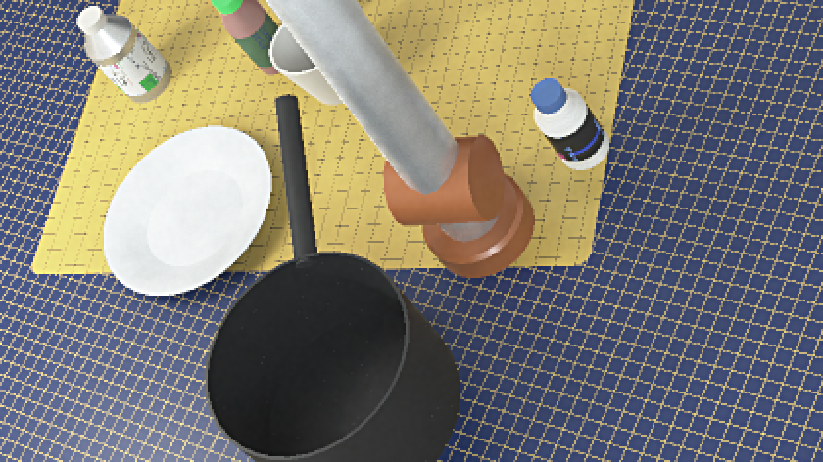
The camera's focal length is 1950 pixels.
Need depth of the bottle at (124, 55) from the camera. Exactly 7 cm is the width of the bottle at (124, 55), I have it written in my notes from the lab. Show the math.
Real size ≈ 7.0 cm (given)
Edge pixels: (104, 70), (140, 34)
Apparent size = sqrt((140 - 104)^2 + (70 - 34)^2) = 51 px
Distance = focal length * real size / apparent size = 1950 * 7.0 / 51 = 267.6 cm
